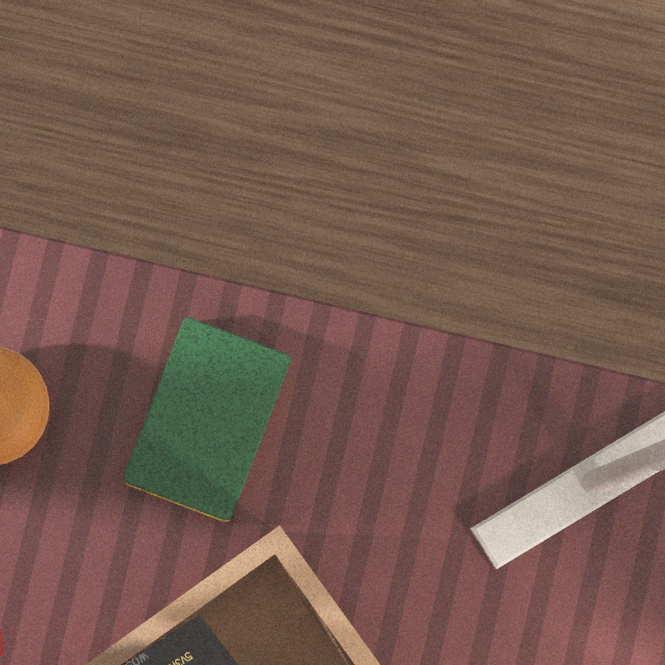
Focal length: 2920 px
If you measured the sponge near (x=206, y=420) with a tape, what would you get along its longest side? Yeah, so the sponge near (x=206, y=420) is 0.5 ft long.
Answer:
0.5 ft
